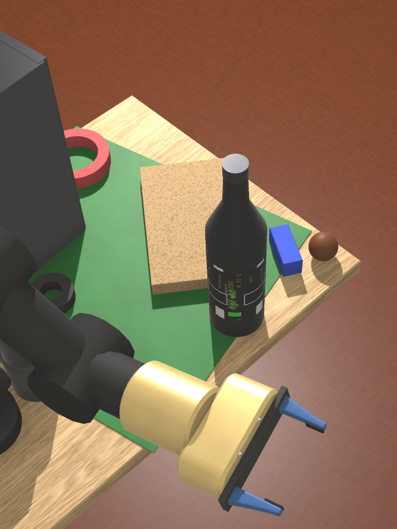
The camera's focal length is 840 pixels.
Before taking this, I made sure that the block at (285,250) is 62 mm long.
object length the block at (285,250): 62 mm
